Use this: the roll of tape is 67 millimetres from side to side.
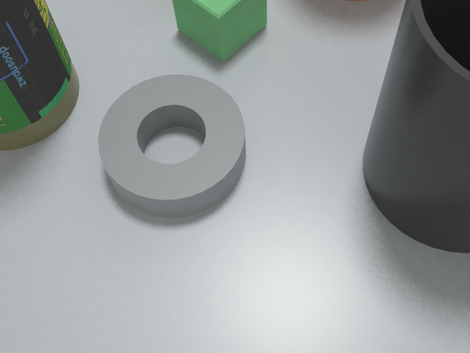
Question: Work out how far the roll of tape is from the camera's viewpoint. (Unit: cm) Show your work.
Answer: Real size ≈ 6.7 cm (from the question)
Edges: (109, 178), (240, 112)
Size in the image = √((240 - 109)² + (178 - 112)²) = 147 px
Focal length ≈ 600 px
Distance = focal length × real size / size in the image = 600 × 6.7 / 147 = 27.3 cm
